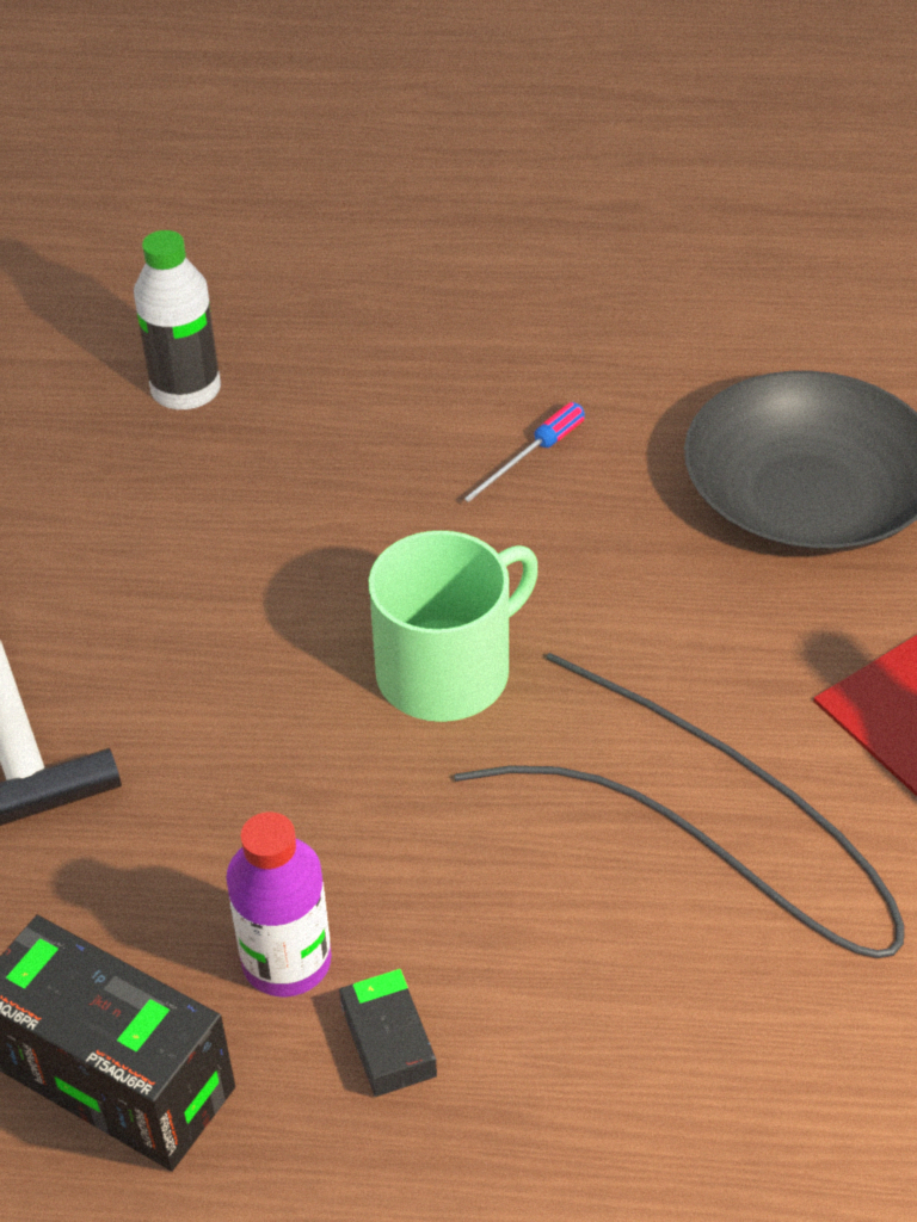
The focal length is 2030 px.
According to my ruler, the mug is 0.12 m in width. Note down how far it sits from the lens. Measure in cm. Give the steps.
Real size ≈ 12.0 cm (from the question)
Opposite edges: (372, 611), (507, 640)
Size in the image = sqrt((507 - 372)^2 + (640 - 611)^2) = 138 px
Depth = focal length * real size / size in the image = 2030 * 12.0 / 138 = 176.5 cm
